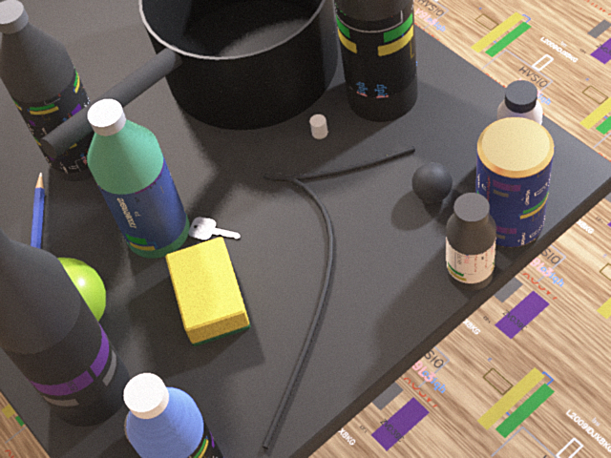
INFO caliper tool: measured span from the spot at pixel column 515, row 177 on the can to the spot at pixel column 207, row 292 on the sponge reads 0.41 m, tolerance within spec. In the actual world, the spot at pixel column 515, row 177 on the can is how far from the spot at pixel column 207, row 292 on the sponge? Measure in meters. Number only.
0.41
